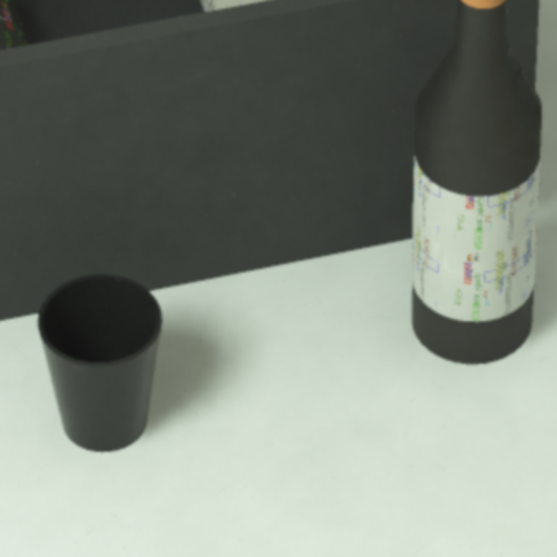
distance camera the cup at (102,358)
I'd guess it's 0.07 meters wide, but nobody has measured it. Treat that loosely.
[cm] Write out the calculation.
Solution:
Actual size ≈ 6.4 cm
Edge pixels: (47, 363), (155, 363)
Size in pixels = 155 − 47 = 108 px
Focal length ≈ 4850 px
Distance = focal length × actual size ÷ size in pixels = 4850 × 6.4 ÷ 108 = 287.4 cm
